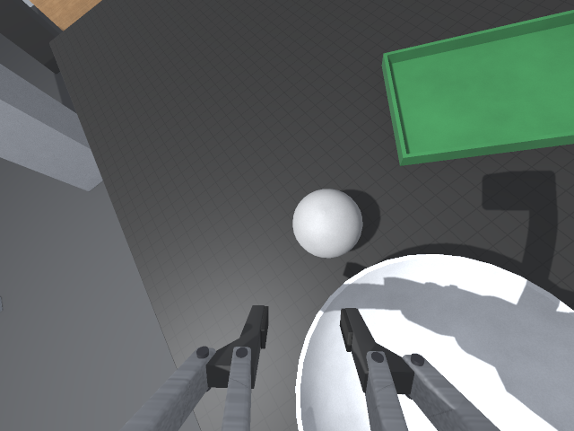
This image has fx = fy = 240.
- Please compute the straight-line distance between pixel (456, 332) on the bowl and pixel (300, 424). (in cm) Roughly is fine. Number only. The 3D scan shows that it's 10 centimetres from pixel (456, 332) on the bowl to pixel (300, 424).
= 10
